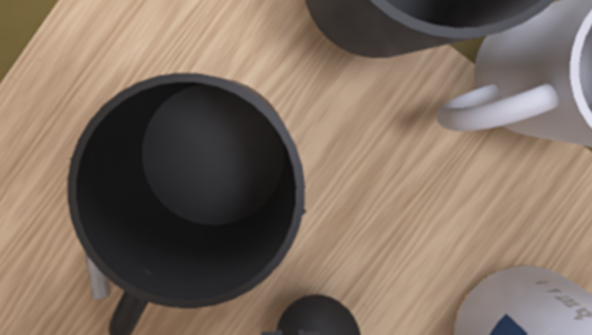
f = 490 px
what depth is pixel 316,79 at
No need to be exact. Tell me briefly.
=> Estimated at 26 cm.
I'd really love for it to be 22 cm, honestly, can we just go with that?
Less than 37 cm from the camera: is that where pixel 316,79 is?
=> Yep.
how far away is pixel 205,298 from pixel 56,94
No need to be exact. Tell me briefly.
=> About 15 cm.
